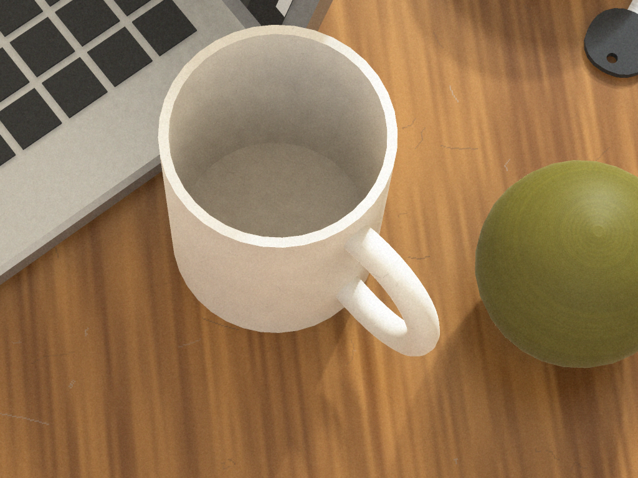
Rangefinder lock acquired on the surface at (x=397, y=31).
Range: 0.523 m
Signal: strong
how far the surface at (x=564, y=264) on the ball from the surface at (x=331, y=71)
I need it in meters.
0.076
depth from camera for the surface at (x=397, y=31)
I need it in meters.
0.523
